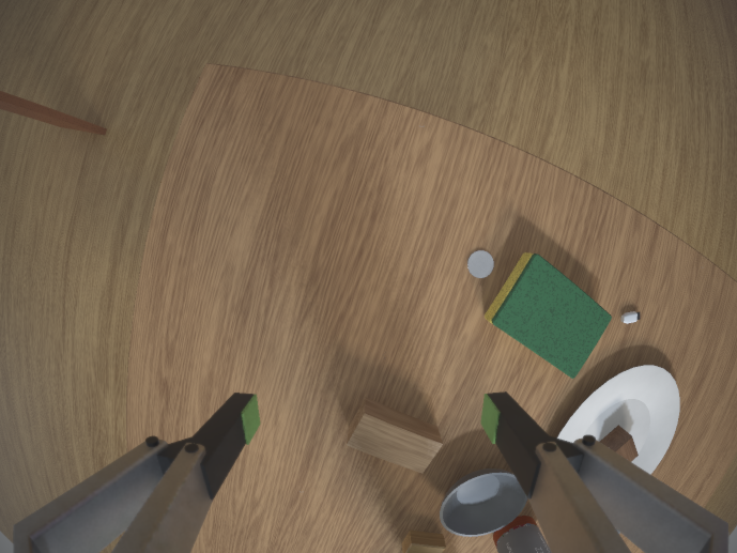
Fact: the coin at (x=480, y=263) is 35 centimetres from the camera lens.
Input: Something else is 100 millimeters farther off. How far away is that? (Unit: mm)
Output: 450 millimeters
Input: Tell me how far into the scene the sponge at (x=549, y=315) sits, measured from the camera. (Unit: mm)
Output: 325 millimeters
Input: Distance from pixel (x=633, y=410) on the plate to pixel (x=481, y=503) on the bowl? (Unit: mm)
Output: 252 millimeters
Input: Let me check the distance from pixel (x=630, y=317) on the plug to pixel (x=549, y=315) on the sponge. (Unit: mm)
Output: 143 millimeters
